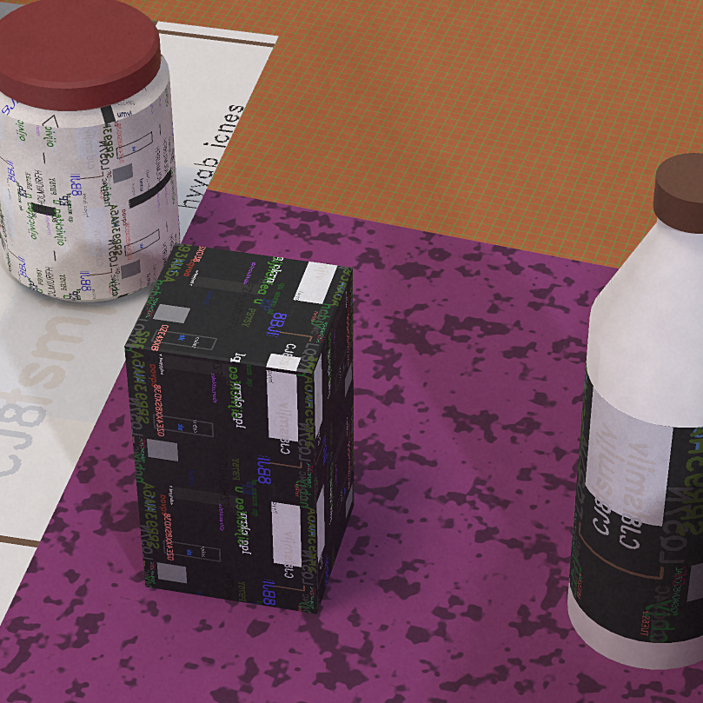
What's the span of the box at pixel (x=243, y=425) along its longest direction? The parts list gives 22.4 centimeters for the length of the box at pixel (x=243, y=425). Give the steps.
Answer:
True size = 22.4 cm, as given
Answer: 22.4 cm
